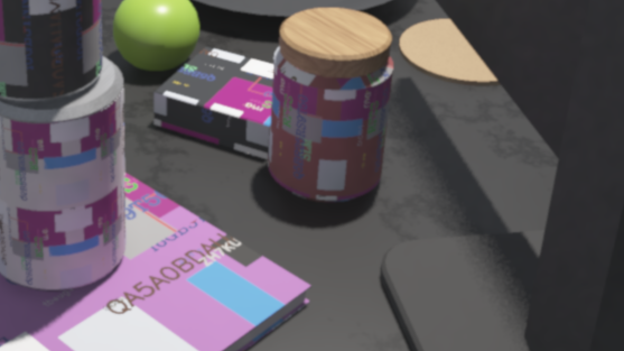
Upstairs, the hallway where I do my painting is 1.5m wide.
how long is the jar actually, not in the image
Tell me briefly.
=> The span of the jar along its longest direction is 0.114m.
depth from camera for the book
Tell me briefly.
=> The book sits 0.548m from the camera.
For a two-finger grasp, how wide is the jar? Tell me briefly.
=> For the jar, the width is 0.067m.
